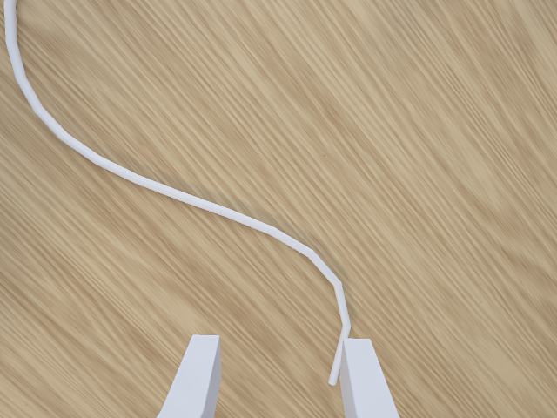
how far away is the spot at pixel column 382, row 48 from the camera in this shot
approximately 17.2 centimetres
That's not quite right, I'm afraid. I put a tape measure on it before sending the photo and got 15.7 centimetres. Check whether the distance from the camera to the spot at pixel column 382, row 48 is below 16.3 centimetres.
yep
